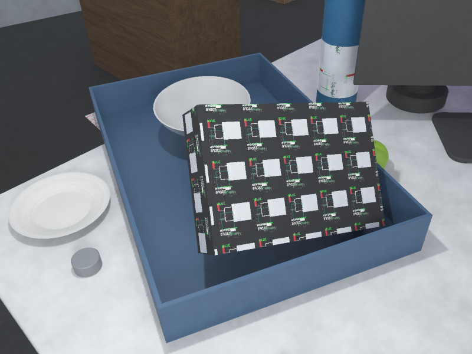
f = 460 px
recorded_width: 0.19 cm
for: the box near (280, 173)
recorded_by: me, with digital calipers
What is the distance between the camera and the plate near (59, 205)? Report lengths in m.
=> ~0.806 meters.
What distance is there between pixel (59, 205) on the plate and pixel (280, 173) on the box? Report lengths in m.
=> ~0.413 meters.
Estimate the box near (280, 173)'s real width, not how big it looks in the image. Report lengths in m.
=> That 0.19 cm doesn't fit this picture. I'd estimate 0.189 meters.
